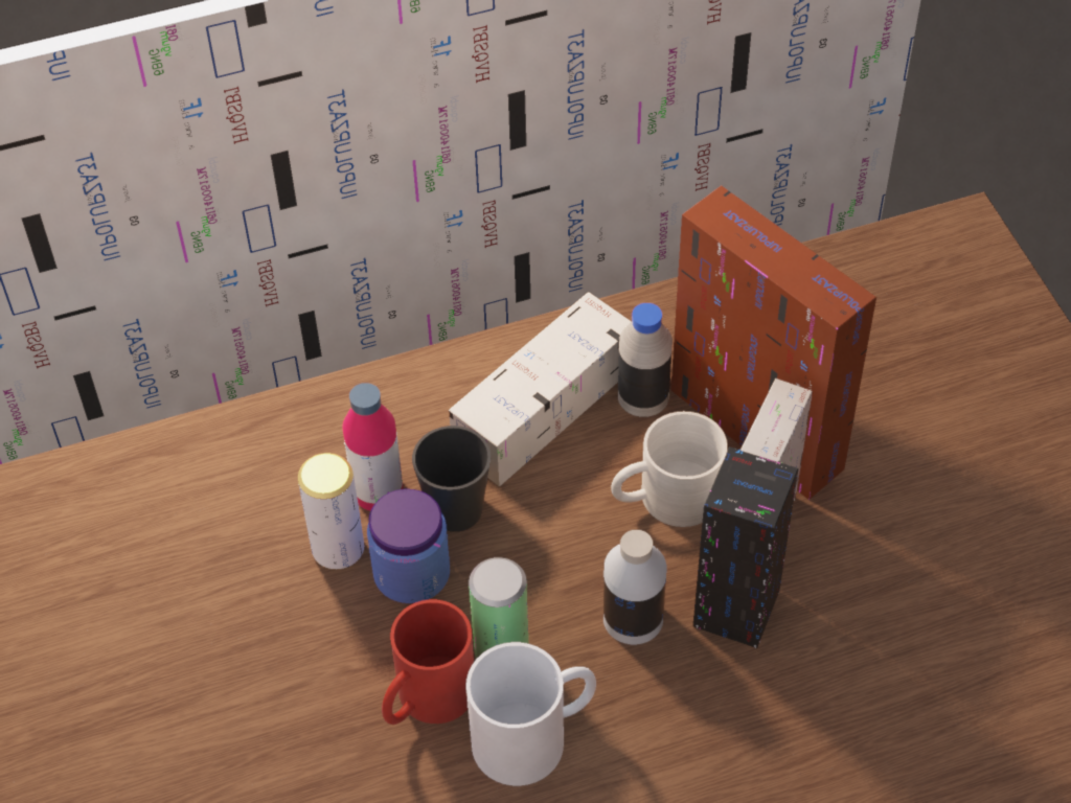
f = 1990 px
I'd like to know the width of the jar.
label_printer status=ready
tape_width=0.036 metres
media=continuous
~0.07 metres.
